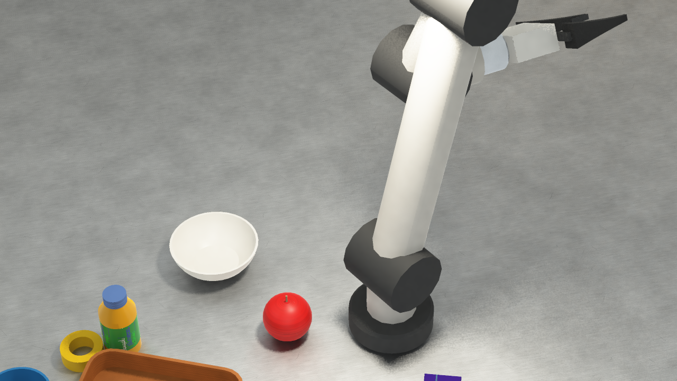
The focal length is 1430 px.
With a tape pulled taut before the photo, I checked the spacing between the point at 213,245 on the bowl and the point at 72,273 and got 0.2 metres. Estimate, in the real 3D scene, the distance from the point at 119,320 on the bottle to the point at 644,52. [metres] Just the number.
1
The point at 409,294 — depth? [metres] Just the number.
1.8
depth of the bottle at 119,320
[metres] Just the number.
1.8
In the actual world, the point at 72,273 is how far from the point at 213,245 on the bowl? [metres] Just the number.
0.2
